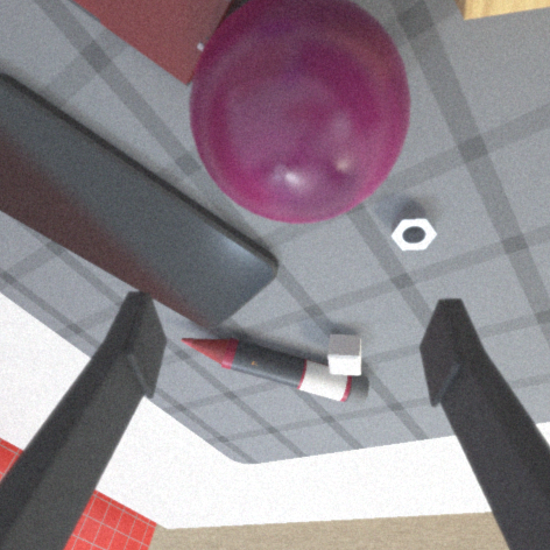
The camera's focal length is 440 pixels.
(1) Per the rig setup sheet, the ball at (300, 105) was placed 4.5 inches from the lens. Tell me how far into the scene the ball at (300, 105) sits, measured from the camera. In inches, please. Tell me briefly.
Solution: 4.5 inches from the camera.
